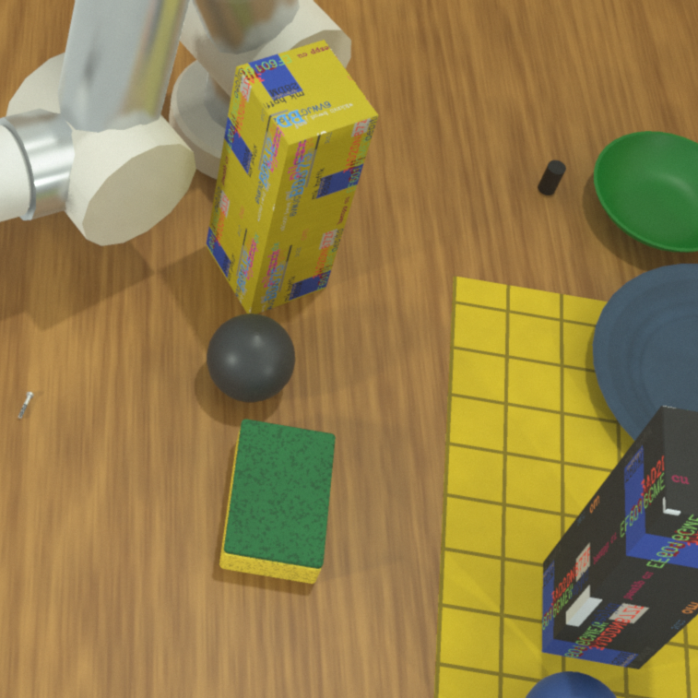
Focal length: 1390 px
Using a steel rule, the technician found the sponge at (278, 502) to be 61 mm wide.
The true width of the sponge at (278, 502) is 61 mm.
